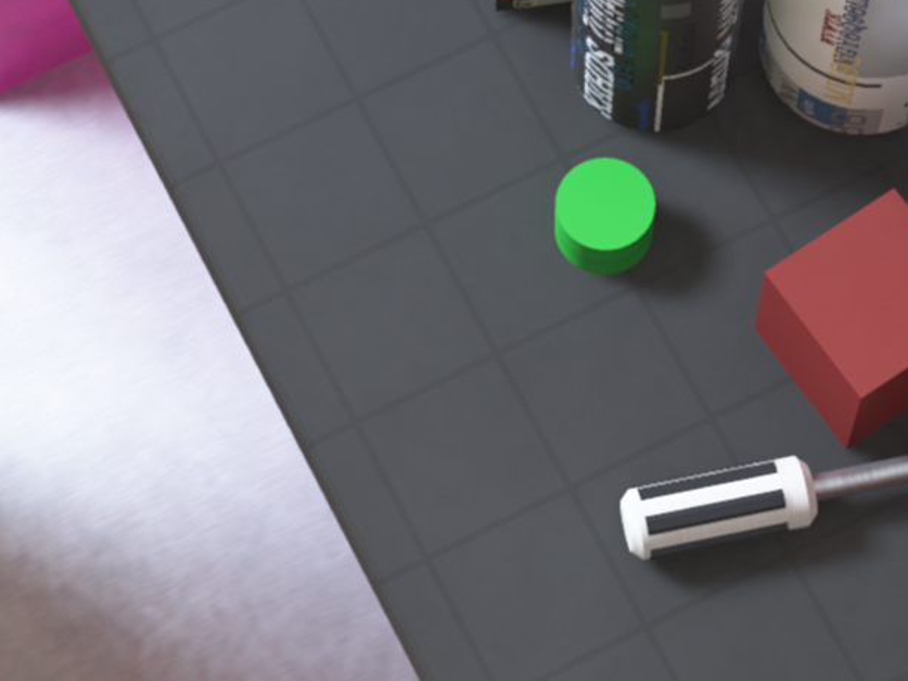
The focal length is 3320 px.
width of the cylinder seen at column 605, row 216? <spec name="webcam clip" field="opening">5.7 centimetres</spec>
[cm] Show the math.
Distance from the camera ≈ 104.1 cm
Edge pixels: (555, 216), (652, 216)
Apparent span = 652 − 555 = 97 px
Real span = distance from the camera × apparent span / focal length = 104.1 × 97 / 3320 = 3.0 cm
